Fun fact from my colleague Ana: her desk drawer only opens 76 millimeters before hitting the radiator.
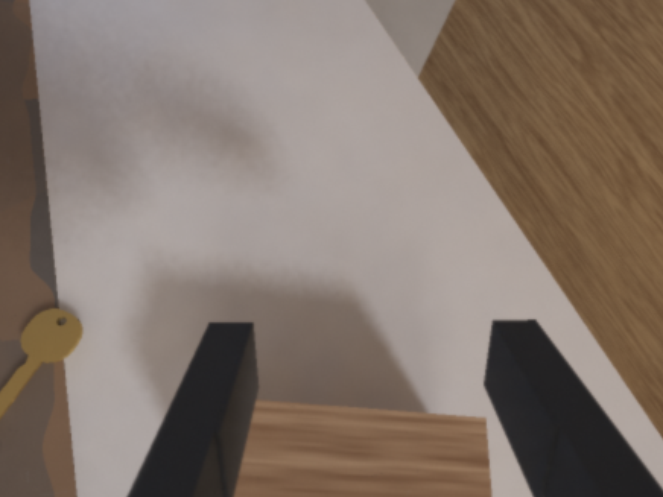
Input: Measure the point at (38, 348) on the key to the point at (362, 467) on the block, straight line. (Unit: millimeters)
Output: around 147 millimeters
